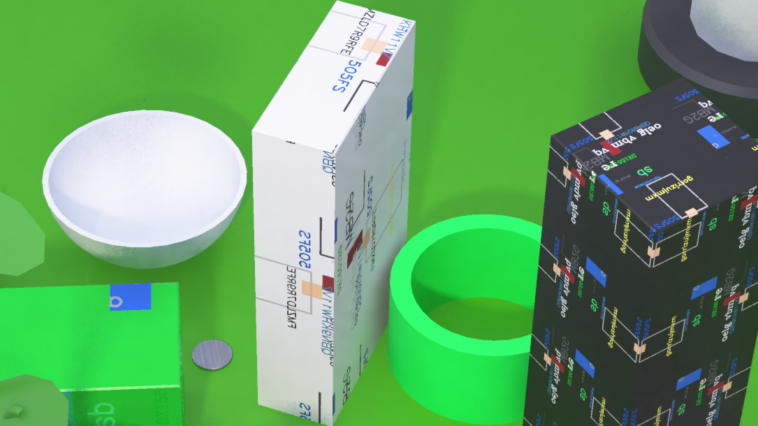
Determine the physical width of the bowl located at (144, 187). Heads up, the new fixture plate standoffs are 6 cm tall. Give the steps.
Distance from the camera ~ 116.9 cm
Endpoints: (43, 189), (244, 189)
Size in the image = 244 - 43 = 201 px
Focal length ~ 2340 px
Real size = distance from the camera * size in the image / focal length = 116.9 * 201 / 2340 = 10.0 cm
